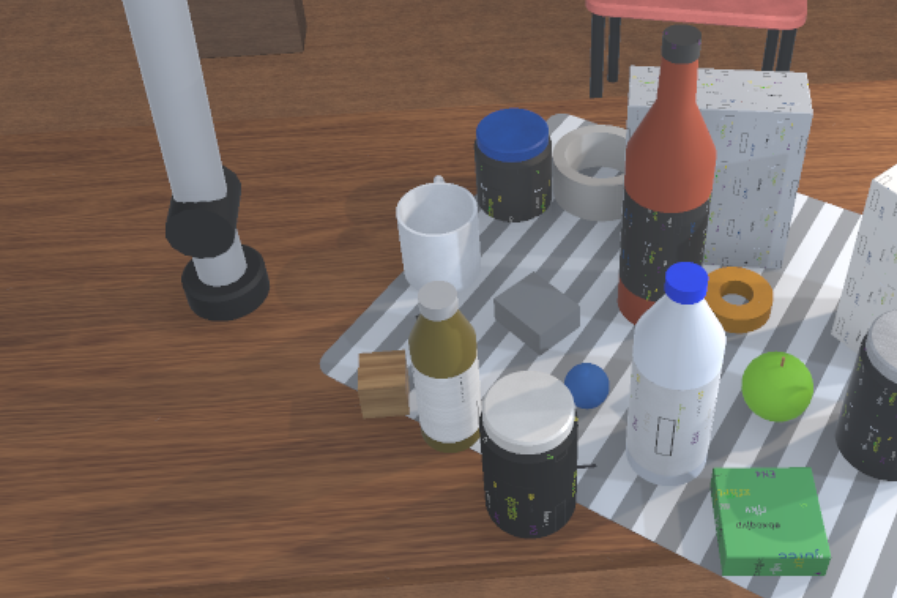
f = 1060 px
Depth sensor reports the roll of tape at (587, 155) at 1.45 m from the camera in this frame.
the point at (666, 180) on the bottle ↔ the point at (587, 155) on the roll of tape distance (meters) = 0.37
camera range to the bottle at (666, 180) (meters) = 1.09
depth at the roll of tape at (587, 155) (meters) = 1.45
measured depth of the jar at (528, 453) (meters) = 0.95
